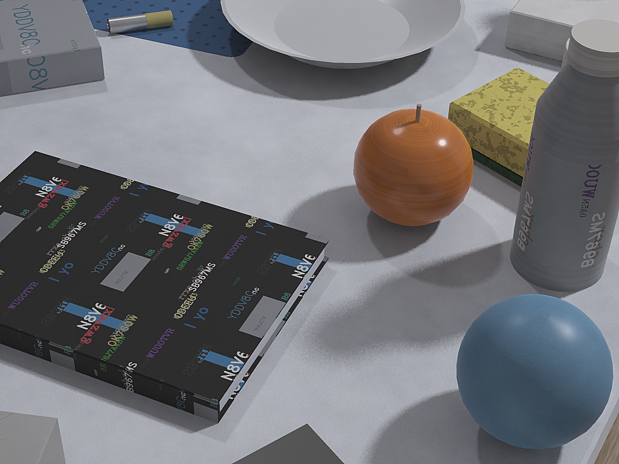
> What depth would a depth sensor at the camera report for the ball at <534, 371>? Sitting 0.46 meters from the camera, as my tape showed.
0.46 meters
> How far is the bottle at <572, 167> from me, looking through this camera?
around 0.535 meters
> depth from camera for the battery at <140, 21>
around 0.777 meters
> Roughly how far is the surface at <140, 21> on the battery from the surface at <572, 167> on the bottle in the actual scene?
around 0.362 meters
